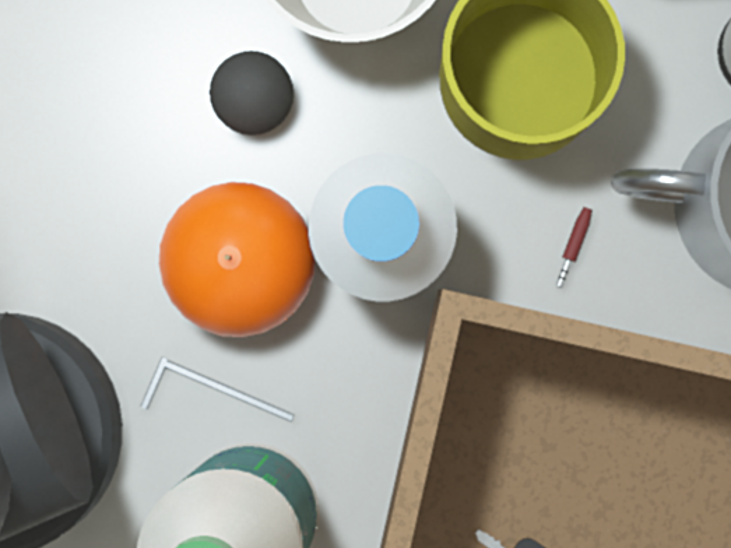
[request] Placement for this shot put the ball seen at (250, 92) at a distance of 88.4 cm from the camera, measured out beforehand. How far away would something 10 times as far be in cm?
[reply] It works out to 884 cm.
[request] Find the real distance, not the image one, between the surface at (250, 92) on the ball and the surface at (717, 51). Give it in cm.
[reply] 26.7 cm
